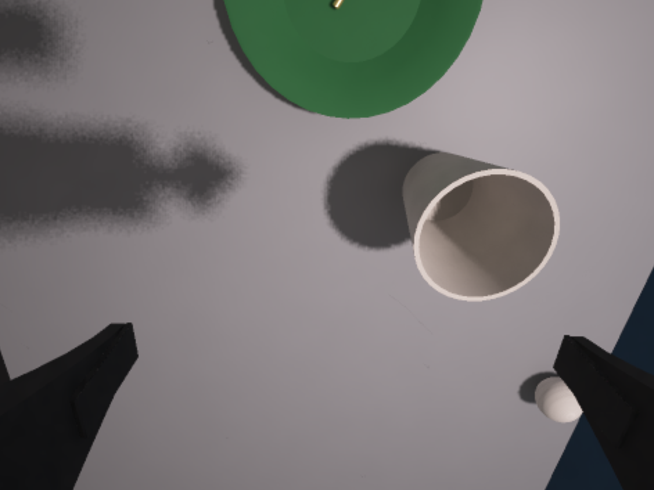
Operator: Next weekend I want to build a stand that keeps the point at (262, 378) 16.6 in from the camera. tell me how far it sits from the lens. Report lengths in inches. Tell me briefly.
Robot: The point at (262, 378) sits about 16 in away.
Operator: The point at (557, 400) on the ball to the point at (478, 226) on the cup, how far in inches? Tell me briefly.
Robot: It comes to 8.3 in.
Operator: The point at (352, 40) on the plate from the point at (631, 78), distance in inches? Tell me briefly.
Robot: Somewhere around 8.2 in.
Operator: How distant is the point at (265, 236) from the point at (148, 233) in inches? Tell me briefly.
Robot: Estimated: 3.9 in.
